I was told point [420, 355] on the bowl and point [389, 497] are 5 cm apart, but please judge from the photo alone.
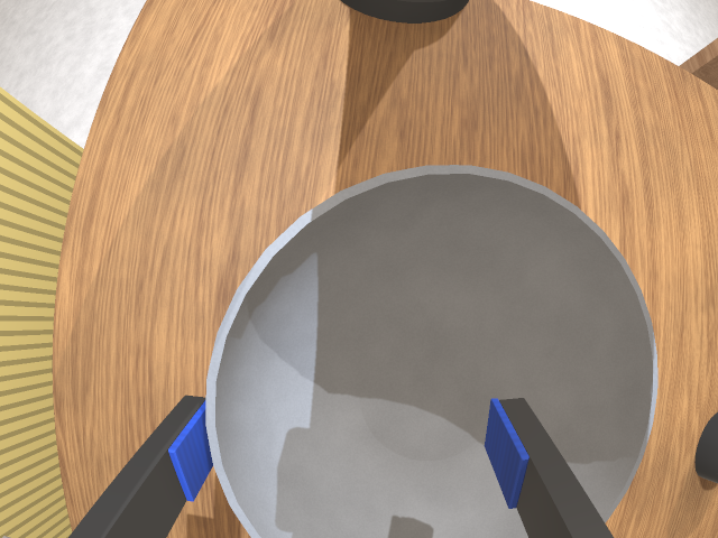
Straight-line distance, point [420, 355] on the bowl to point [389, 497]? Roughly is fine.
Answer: 6 cm
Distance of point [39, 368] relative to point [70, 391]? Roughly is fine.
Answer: 47 cm
